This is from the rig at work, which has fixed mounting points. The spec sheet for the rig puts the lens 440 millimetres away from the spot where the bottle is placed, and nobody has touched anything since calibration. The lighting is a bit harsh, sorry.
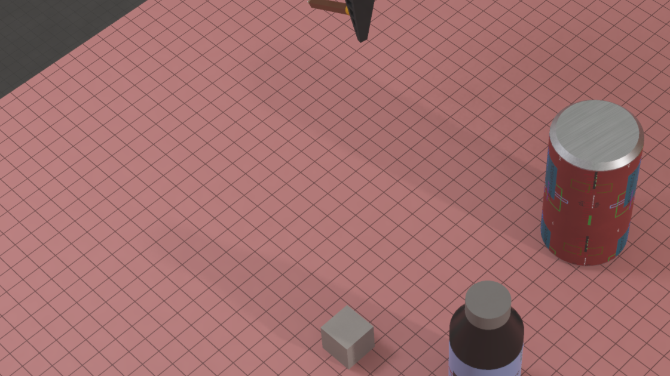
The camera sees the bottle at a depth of 440 millimetres.
